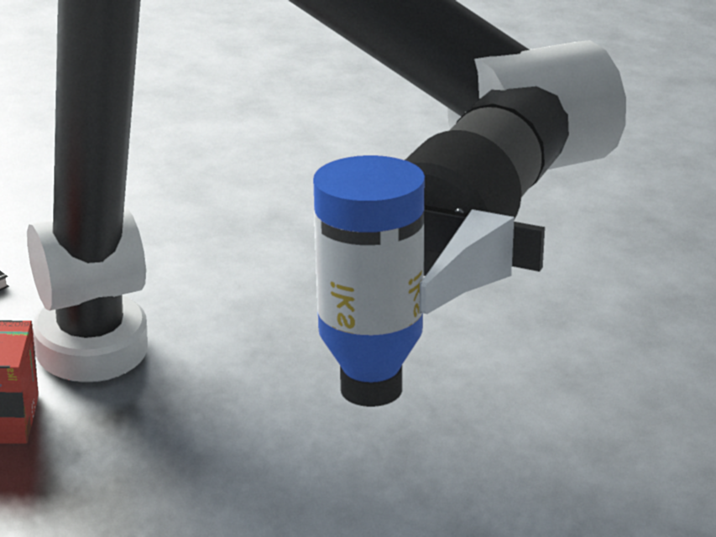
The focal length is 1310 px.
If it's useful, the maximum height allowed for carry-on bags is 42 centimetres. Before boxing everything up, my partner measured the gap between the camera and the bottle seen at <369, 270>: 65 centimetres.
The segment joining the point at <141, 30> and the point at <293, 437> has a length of 96 centimetres.
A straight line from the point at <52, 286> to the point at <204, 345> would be 19 centimetres long.
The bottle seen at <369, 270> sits 65 centimetres from the camera.
